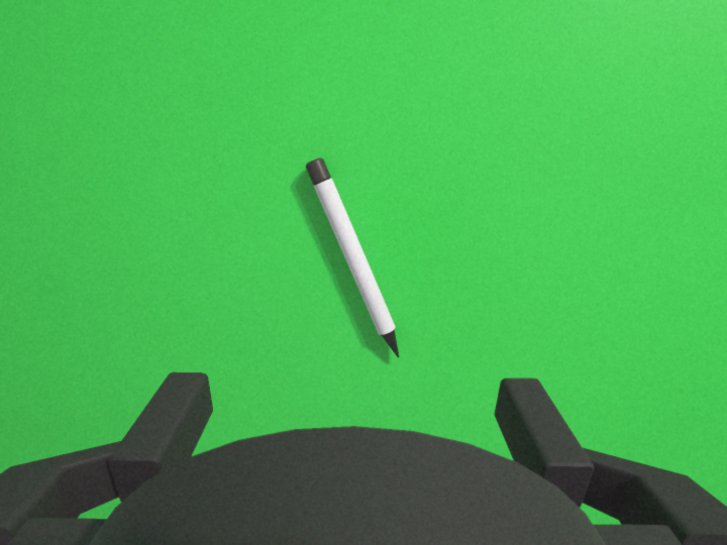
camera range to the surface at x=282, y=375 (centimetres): 22
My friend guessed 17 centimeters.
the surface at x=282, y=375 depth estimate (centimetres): 22
